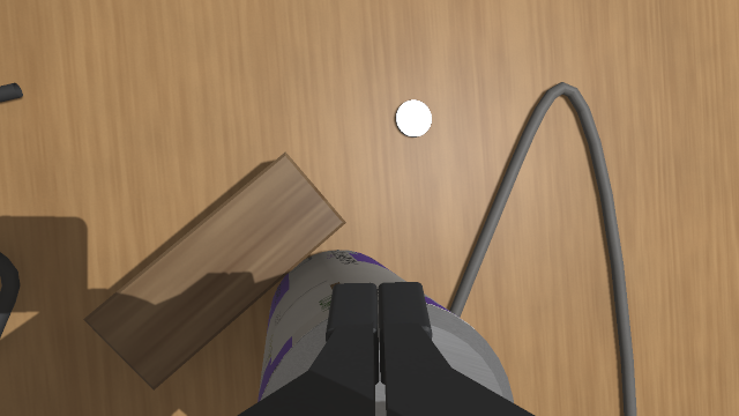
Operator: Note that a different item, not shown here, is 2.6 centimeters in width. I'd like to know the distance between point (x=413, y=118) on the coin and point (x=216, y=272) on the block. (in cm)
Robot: 11.9 centimeters
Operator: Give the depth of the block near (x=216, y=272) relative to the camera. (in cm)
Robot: 19 centimeters
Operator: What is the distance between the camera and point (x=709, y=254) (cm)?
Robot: 26.9 centimeters
